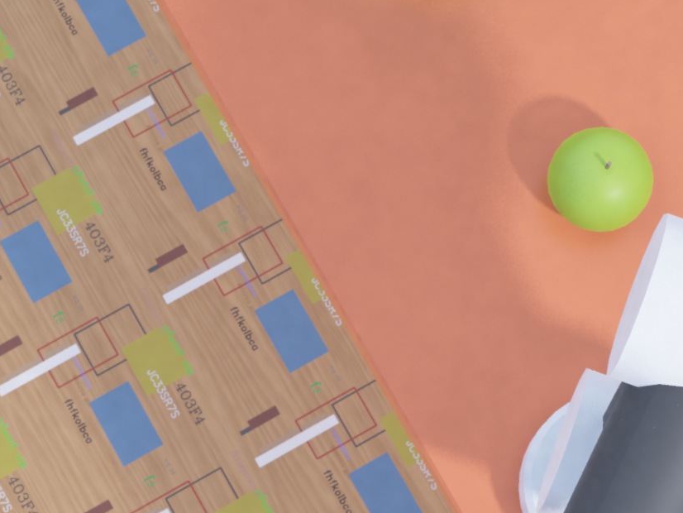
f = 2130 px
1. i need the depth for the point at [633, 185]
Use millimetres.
1244
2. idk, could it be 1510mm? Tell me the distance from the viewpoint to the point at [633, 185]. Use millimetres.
1244
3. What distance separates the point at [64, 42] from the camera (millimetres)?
1957
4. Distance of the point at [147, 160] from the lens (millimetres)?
1936
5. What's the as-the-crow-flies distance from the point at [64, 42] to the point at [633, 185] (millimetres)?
844
